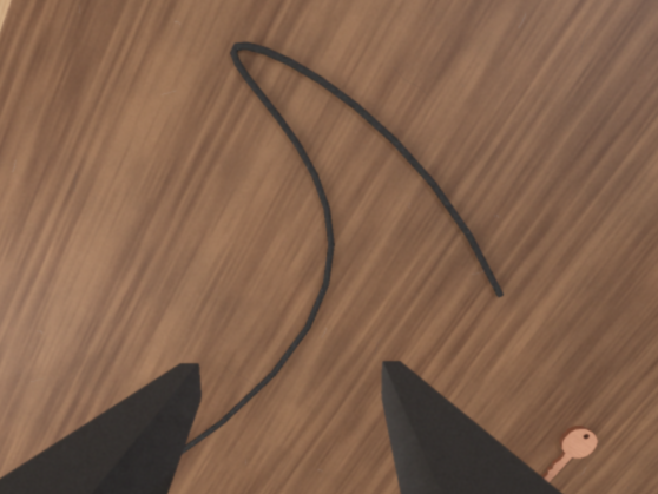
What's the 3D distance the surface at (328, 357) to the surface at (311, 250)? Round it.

Around 7 centimeters, point to point.

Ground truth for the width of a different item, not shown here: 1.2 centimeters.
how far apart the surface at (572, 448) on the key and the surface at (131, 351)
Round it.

Roughly 28 centimeters in a straight line.

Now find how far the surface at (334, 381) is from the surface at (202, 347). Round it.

Looks like 8 centimeters.

